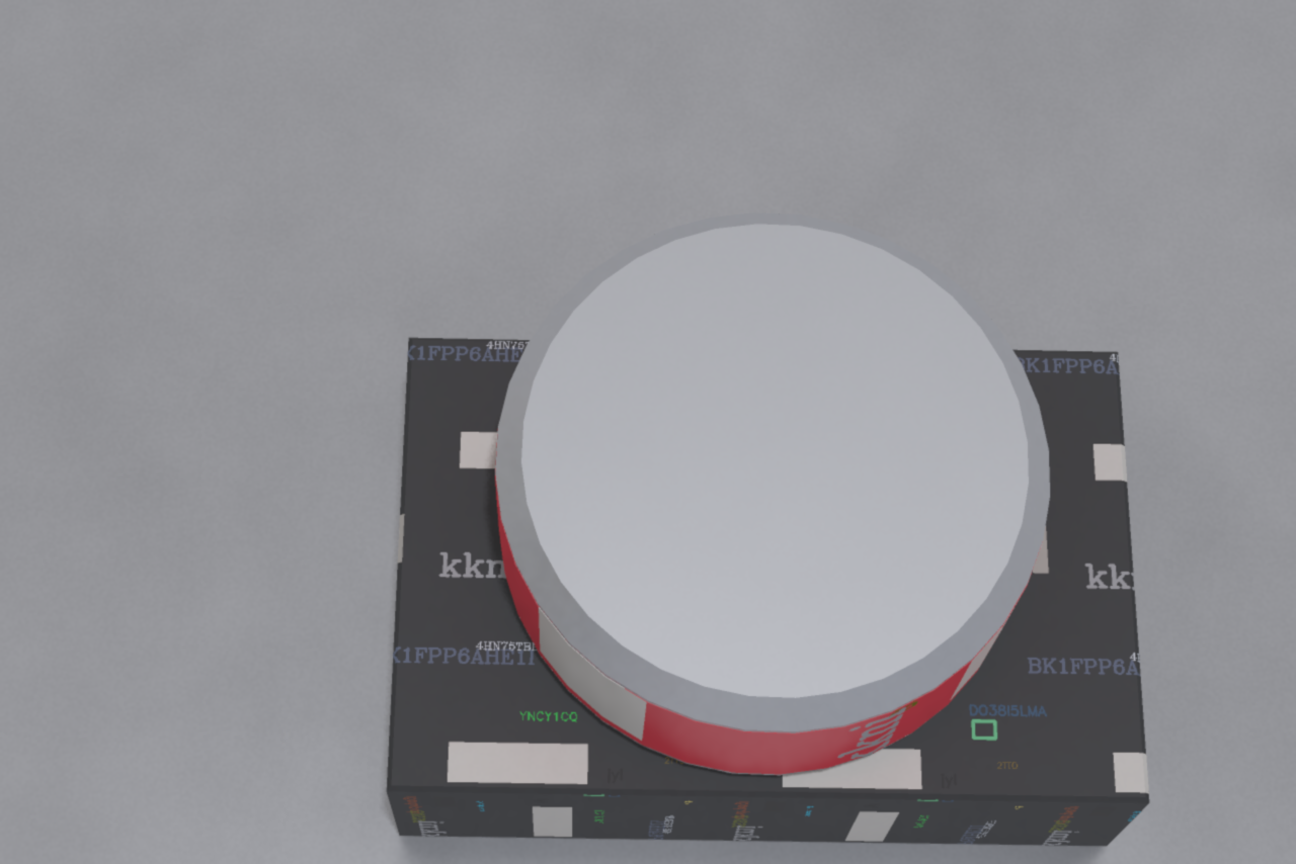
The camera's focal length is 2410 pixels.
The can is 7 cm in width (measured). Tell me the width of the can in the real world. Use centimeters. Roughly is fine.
7
